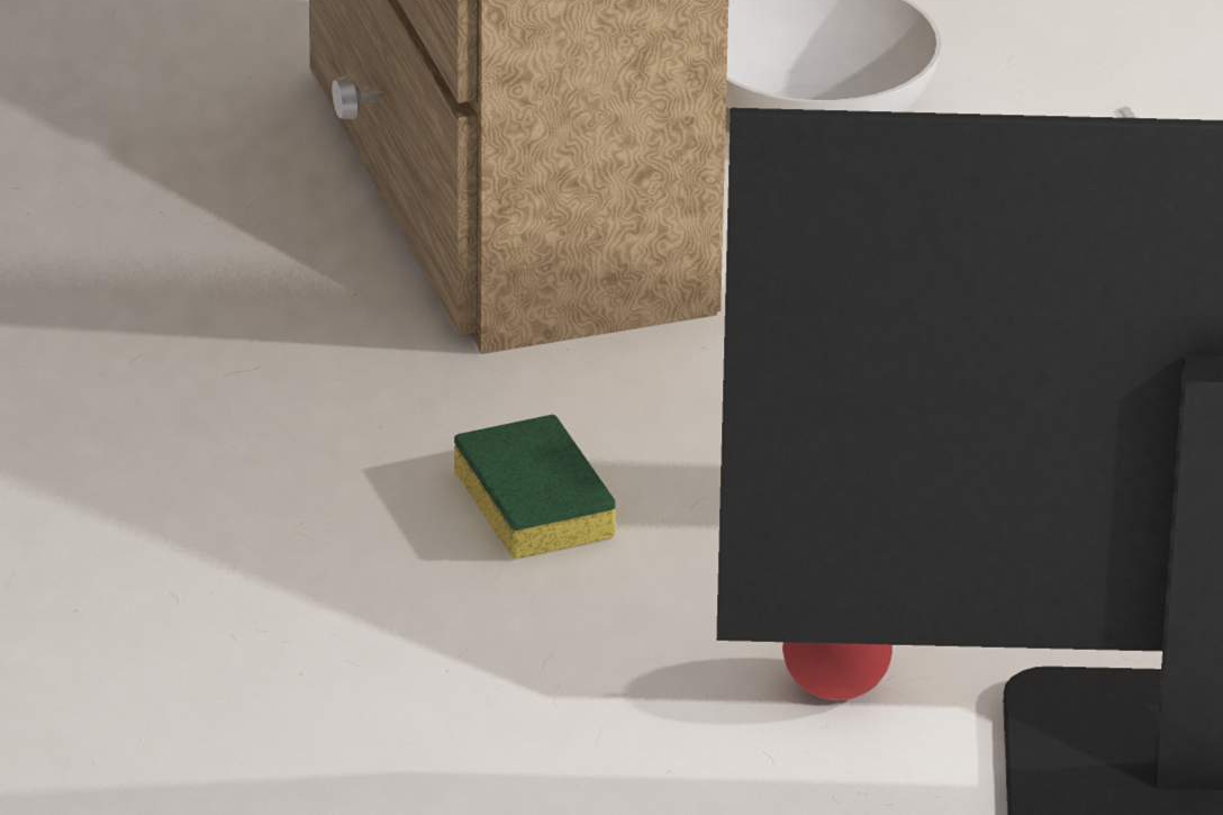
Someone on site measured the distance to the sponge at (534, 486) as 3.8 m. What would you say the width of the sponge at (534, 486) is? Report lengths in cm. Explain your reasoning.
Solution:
Distance from the camera = 380.0 cm, as given
Edges: (485, 518), (583, 453)
Span in pixels = sqrt((583 - 485)^2 + (518 - 453)^2) = 118 px
Focal length: about 6560 px
Actual span = distance from the camera * span in pixels / focal length = 380.0 * 118 / 6560 = 6.8 cm
